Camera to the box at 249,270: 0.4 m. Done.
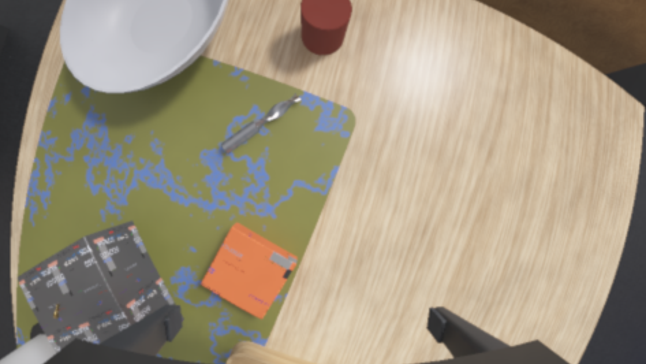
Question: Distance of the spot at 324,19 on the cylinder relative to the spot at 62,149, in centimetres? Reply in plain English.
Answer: The 3D distance between the spot at 324,19 on the cylinder and the spot at 62,149 comes to 45.2 cm.

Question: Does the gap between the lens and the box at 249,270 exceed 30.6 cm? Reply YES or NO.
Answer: YES

